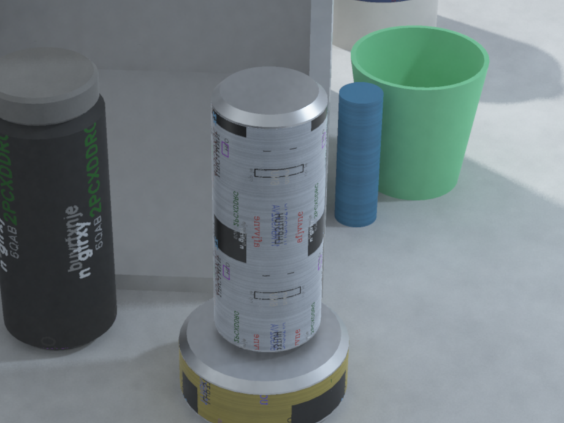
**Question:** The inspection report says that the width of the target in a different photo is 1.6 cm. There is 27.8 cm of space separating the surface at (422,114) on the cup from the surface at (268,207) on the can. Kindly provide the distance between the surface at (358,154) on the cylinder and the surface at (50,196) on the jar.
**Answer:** Straight line: 26.7 cm.

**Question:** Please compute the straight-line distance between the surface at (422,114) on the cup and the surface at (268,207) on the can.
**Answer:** 27.8 cm

